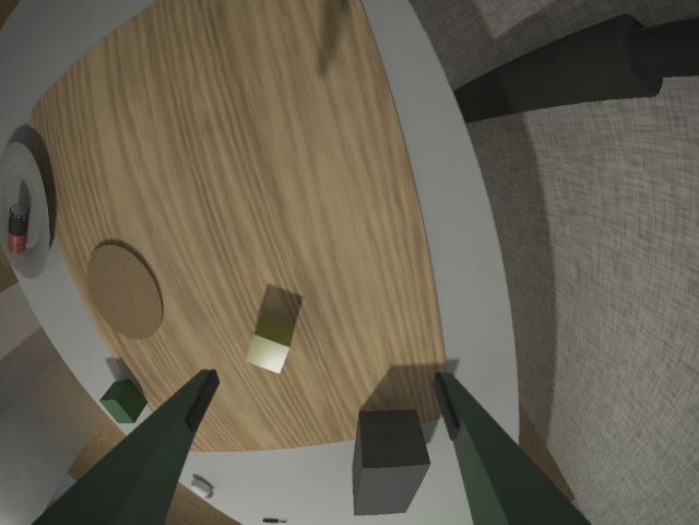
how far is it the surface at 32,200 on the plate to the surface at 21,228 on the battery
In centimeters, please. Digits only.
3.2
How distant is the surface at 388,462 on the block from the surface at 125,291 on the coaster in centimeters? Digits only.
28
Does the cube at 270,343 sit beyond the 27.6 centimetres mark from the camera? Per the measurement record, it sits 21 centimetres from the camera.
no
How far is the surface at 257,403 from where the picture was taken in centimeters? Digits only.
27
